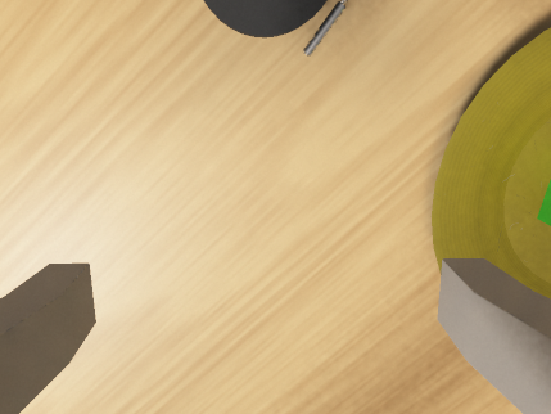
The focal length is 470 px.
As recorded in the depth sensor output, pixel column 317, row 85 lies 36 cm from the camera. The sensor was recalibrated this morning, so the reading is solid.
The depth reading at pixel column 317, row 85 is 36 cm.
